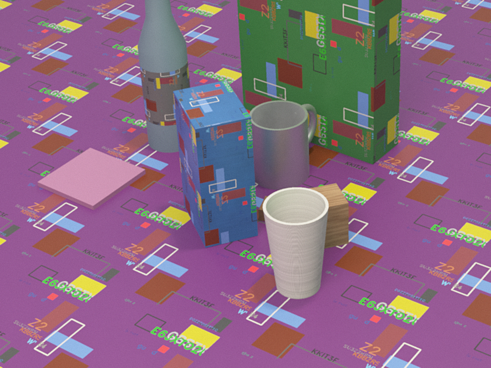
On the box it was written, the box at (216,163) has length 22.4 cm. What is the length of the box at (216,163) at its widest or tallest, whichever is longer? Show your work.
Physical span = 22.4 cm (as stated)
So the length is 22.4 cm.
